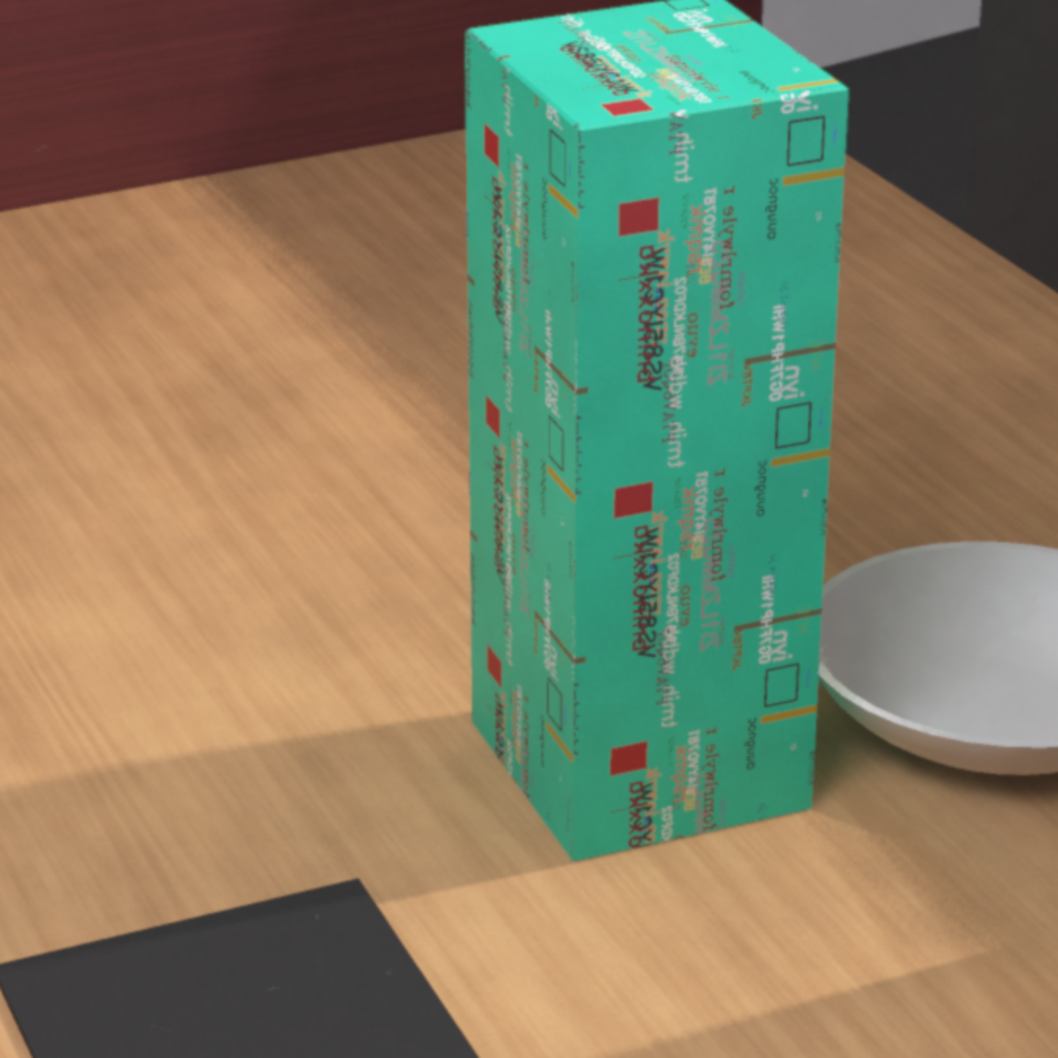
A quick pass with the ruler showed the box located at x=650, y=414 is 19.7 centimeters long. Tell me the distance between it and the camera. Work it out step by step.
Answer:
Physical span: about 19.7 cm (from the question)
Edge pixels: (656, 4), (663, 840)
Apparent span = sqrt((663 - 656)^2 + (840 - 4)^2) = 836 px
Focal length: about 3160 px
Depth = focal length * physical span / apparent span = 3160 * 19.7 / 836 = 74.5 cm
